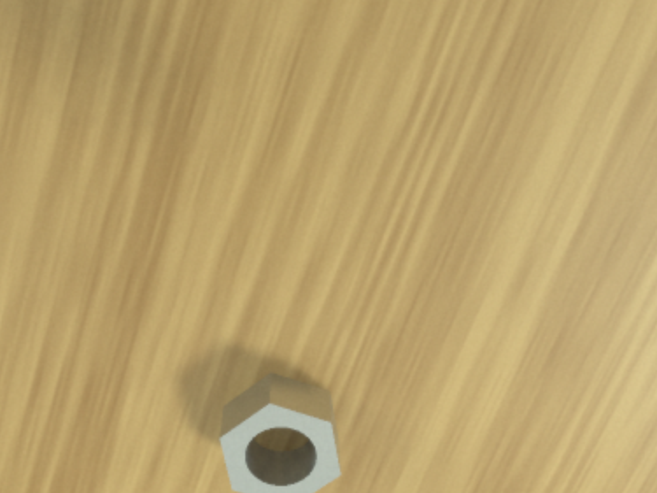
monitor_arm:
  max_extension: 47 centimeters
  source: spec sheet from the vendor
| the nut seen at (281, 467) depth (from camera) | 20 centimeters |
